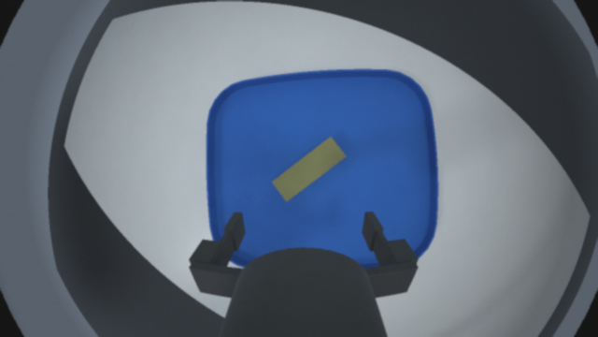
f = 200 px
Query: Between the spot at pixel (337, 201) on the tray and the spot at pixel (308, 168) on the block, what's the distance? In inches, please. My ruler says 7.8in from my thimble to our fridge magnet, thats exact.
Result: 2
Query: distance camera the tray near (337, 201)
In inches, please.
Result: 8.8
